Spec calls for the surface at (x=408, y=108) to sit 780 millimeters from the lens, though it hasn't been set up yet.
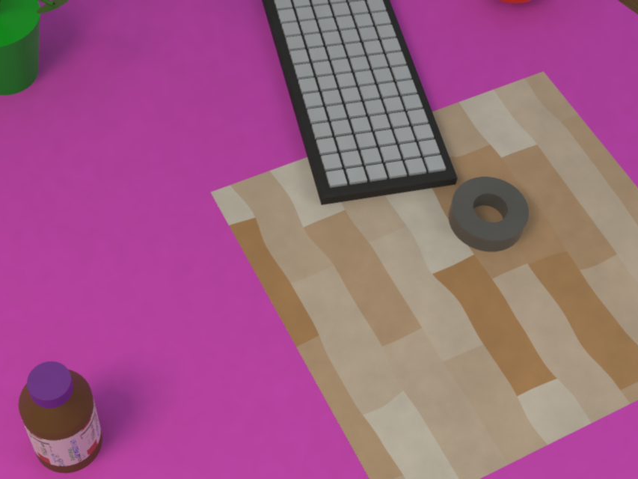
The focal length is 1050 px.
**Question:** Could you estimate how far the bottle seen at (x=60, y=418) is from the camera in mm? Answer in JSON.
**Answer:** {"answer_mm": 737}

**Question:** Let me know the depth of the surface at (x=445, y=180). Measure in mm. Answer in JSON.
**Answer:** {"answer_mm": 972}

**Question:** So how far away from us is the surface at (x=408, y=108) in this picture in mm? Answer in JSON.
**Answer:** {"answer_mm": 1010}

